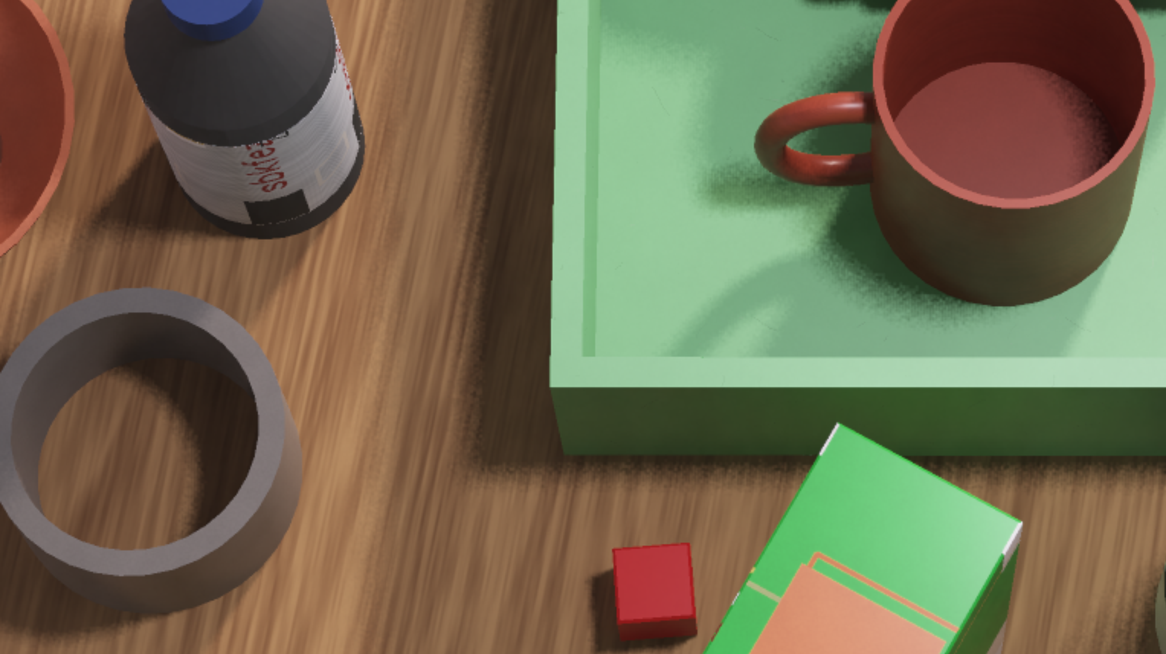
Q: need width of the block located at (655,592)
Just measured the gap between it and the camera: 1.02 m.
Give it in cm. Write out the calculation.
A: Depth = 102.0 cm, as given
Opposite edges: (615, 594), (694, 588)
Size in the image = √((694 − 615)² + (594 − 588)²) = 79 px
Focal length ≈ 4390 px
Real size = depth × size in the image ÷ focal length = 102.0 × 79 ÷ 4390 = 1.8 cm
